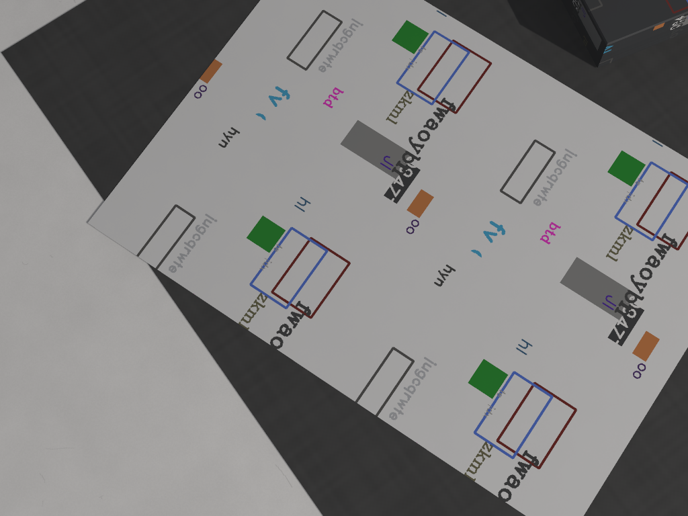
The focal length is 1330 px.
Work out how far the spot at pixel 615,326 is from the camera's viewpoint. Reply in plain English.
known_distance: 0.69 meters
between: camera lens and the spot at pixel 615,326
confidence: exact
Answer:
You said it's 0.69 meters.
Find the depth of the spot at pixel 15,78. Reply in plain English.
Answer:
It's 0.733 meters away.
